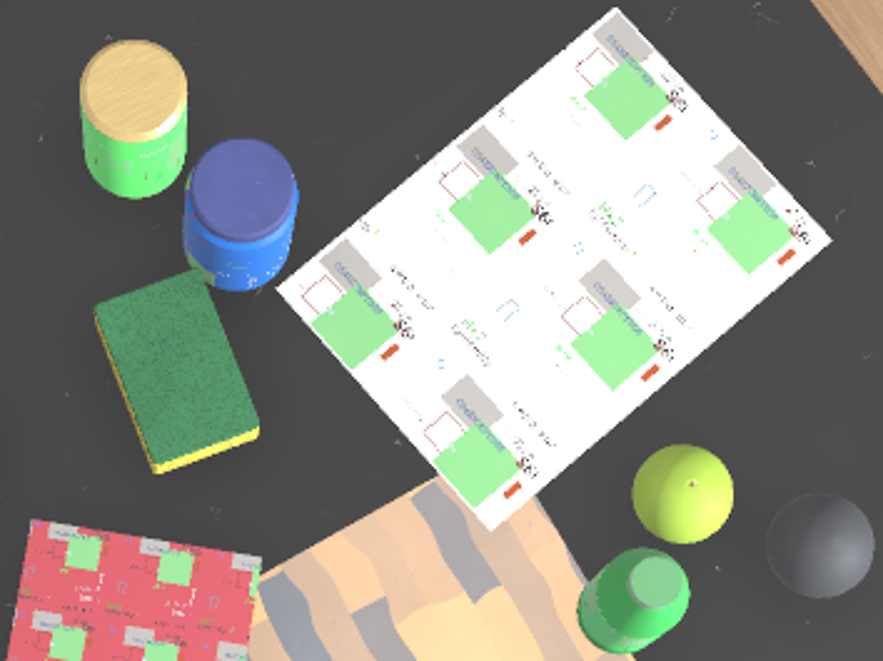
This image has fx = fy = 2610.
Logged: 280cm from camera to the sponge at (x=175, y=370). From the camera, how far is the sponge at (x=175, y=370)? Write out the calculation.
Depth ≈ 280.0 cm (your figure)
There's nothing to calculate: the depth is 280.0 cm.
